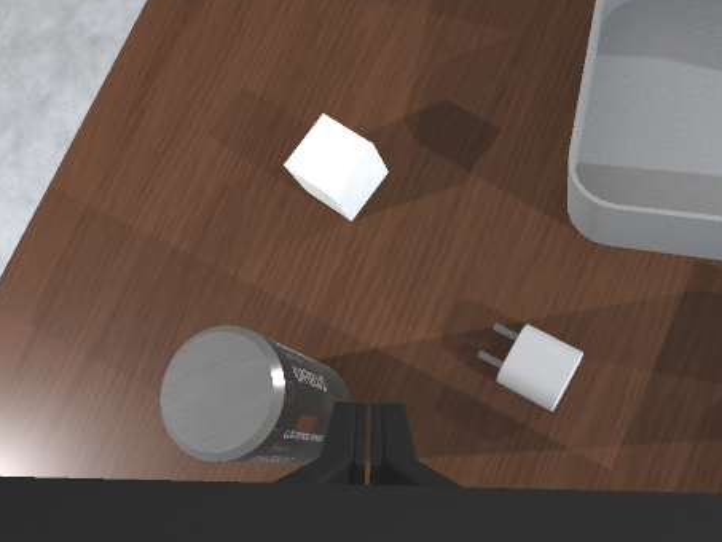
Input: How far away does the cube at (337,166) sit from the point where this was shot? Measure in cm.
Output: 43.2 cm
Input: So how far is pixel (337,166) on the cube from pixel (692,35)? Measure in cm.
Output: 24.2 cm
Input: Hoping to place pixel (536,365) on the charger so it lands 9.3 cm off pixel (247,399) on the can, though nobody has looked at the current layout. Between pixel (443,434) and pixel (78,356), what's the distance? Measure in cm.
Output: 27.3 cm
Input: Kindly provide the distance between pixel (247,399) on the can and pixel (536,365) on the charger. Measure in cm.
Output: 16.6 cm
